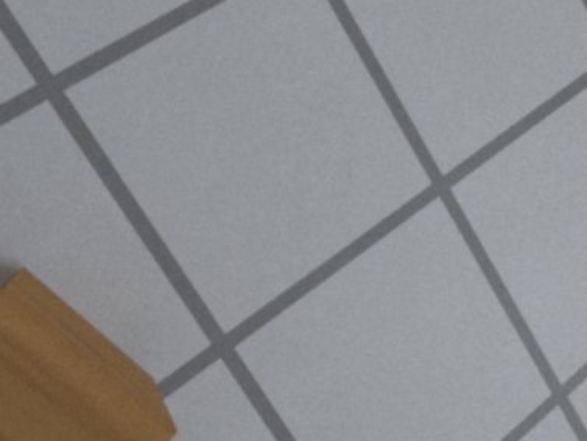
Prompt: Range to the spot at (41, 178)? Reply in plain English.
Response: Depth: 10.6 cm.

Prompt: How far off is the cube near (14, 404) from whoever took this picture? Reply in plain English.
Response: 7.9 cm from the camera.

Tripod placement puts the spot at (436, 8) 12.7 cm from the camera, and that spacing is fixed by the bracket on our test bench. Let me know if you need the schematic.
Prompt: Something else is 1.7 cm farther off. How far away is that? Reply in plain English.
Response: That comes to 14.4 cm.

